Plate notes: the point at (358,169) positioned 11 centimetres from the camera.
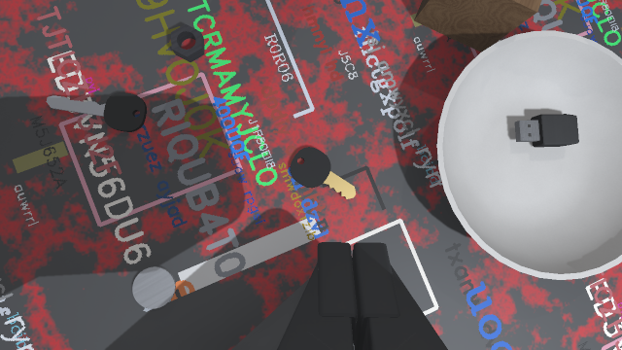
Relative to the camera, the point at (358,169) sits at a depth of 11 centimetres.
